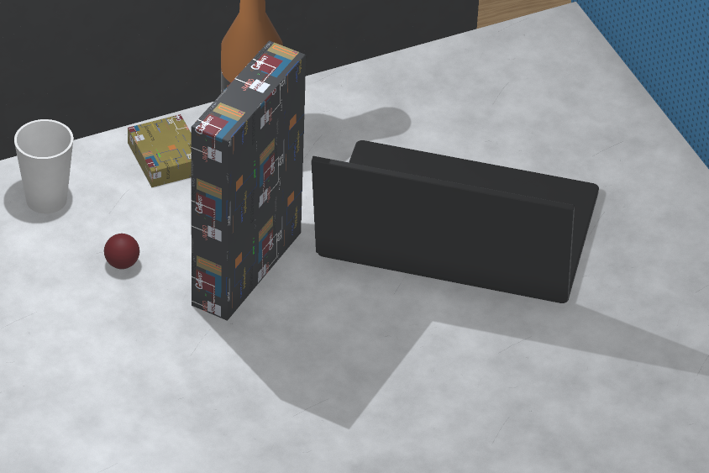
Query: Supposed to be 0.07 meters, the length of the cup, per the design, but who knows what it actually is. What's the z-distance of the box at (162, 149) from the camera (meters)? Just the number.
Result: 3.98
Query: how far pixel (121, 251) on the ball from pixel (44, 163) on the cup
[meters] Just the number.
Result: 0.15
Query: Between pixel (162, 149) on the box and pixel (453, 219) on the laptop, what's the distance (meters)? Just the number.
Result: 0.43
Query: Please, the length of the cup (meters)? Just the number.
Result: 0.12
